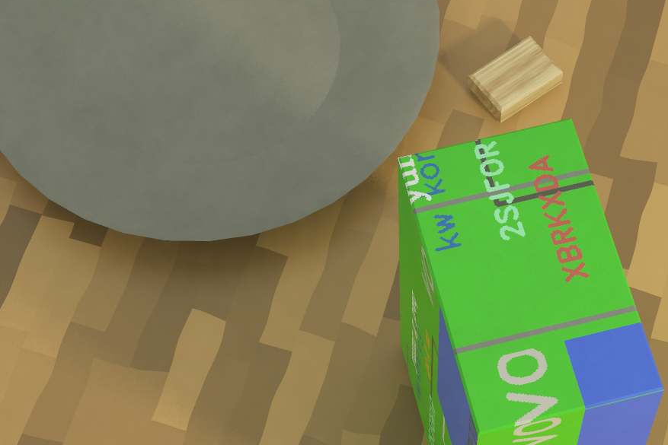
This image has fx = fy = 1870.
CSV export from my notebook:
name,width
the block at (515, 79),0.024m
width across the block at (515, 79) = 0.024m
